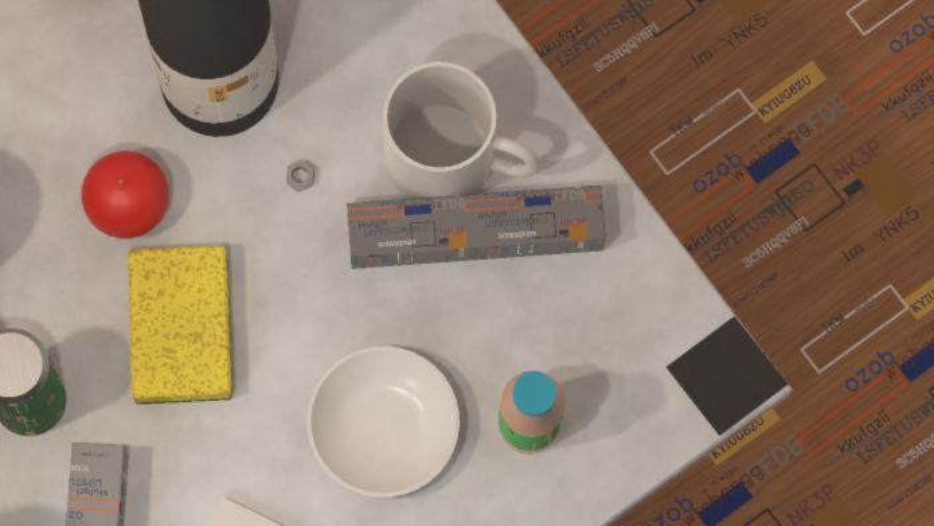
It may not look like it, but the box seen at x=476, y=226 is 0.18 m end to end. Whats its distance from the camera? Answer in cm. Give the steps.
True size = 18.0 cm (as stated)
Edges: (350, 236), (602, 218)
Size in the image = √((602 - 350)² + (236 - 218)²) = 253 px
Focal length ≈ 3500 px
Depth = focal length × true size / size in the image = 3500 × 18.0 / 253 = 249.0 cm
